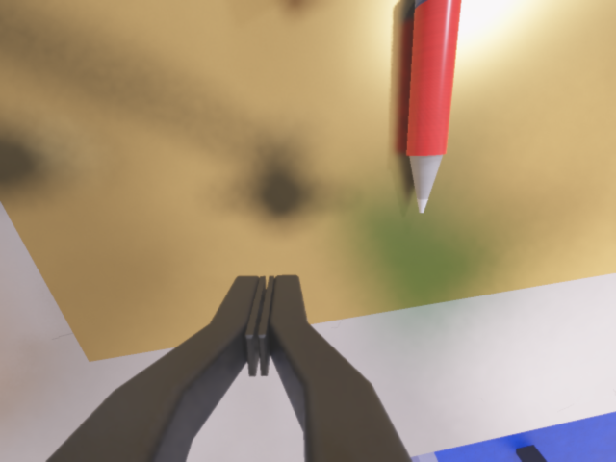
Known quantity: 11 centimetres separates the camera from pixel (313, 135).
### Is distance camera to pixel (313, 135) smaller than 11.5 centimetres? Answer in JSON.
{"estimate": true}

